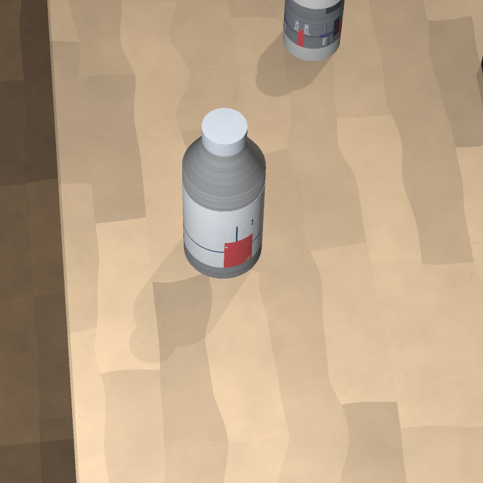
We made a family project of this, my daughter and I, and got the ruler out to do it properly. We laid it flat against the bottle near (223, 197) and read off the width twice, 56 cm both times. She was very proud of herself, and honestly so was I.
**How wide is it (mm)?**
It looks closer to 56 mm, so I'd double-check that 56 cm.

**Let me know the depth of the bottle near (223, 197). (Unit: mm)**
1064 mm

